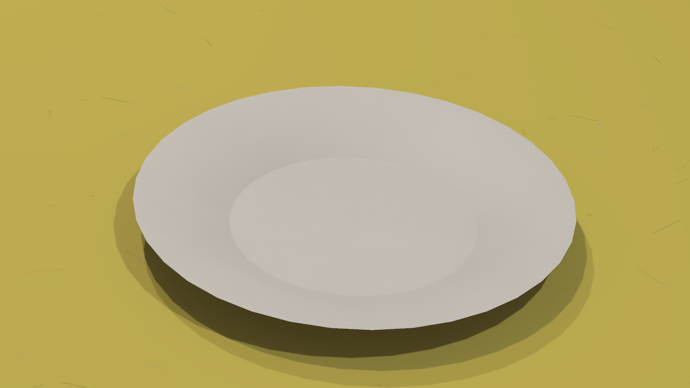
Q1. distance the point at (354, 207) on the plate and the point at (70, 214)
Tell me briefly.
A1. About 112 mm.

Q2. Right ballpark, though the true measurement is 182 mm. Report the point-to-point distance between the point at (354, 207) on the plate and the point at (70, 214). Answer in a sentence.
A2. It's 182 mm.

